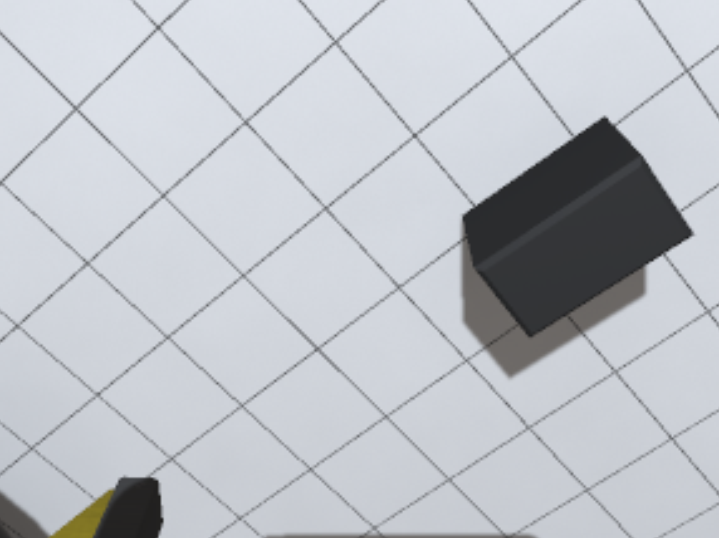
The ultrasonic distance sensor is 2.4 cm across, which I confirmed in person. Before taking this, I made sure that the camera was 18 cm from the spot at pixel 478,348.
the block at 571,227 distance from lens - 14 cm
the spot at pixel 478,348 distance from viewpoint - 18 cm
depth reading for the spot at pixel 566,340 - 18 cm
